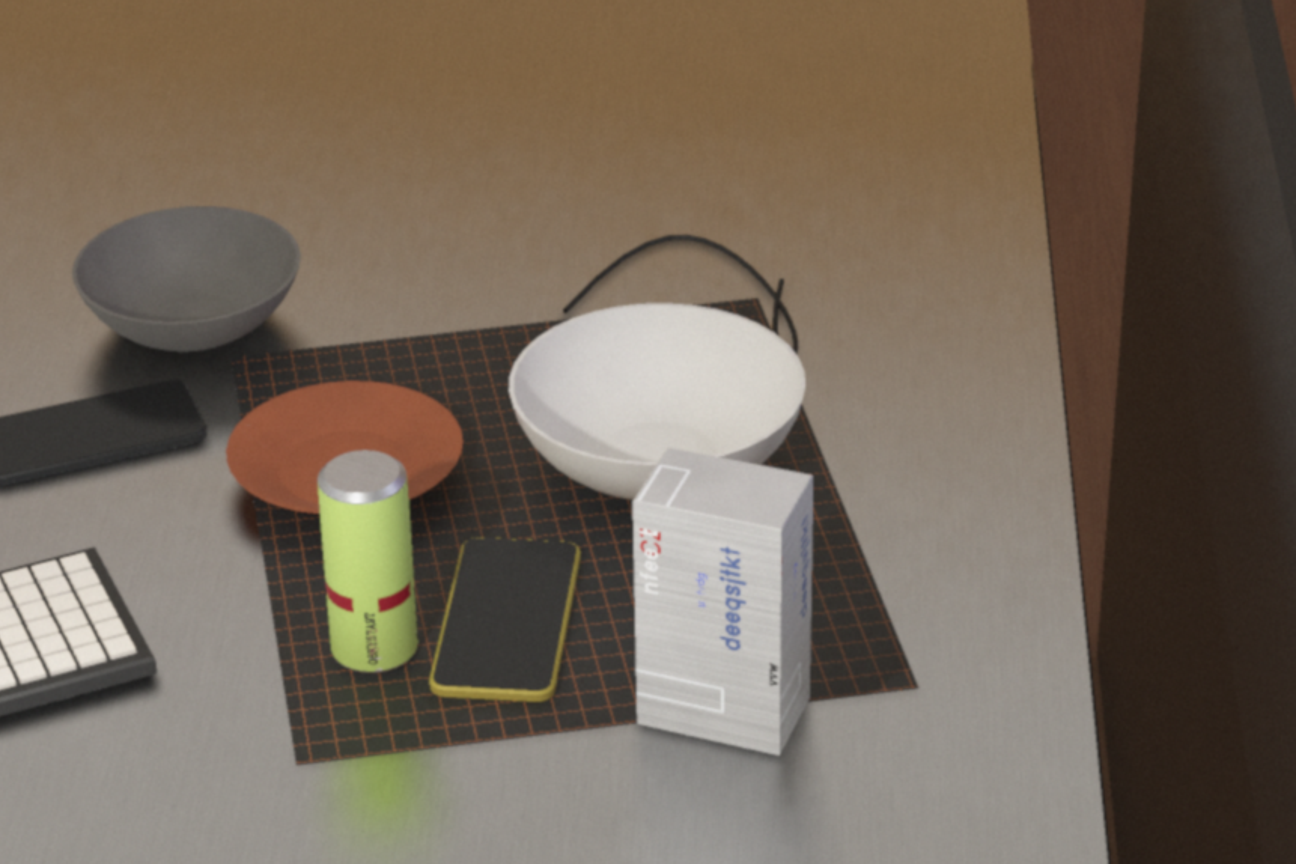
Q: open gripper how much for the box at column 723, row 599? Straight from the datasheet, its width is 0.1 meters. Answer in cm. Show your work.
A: Real size = 10.0 cm (your figure)
Answer: 10.0 cm
